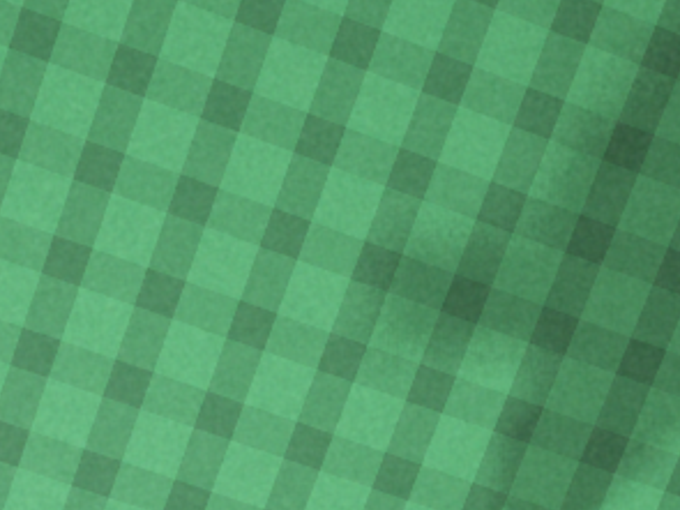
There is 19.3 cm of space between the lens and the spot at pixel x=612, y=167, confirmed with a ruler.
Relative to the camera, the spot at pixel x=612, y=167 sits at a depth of 19.3 cm.
